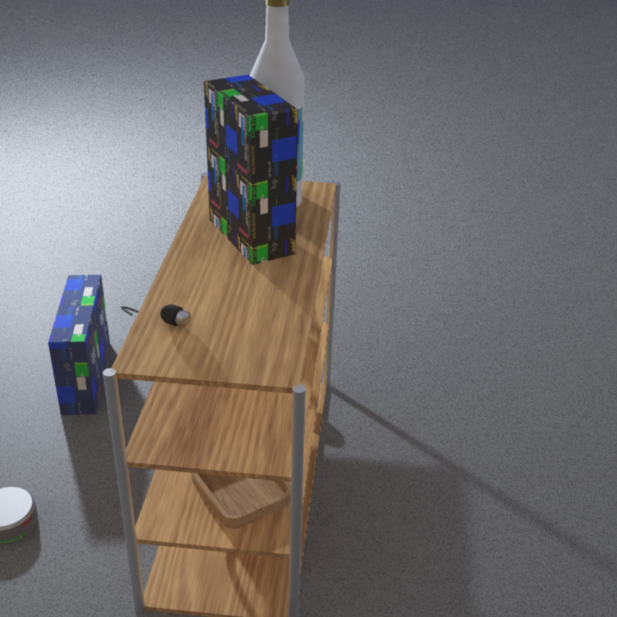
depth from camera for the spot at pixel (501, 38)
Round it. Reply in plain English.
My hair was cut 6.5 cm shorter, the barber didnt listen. Measured from the camera, the spot at pixel (501, 38) is 340 cm away.
